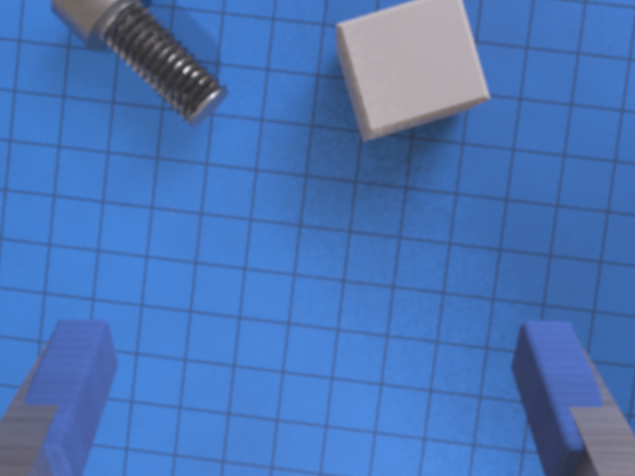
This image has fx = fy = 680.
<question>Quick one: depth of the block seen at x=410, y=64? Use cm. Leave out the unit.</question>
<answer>20.4</answer>
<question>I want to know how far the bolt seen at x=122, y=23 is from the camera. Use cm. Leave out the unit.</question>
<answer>23</answer>
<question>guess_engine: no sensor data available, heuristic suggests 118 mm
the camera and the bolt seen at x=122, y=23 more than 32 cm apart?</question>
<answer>No</answer>
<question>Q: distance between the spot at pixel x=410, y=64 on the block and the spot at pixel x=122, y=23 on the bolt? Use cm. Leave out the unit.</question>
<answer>10.1</answer>
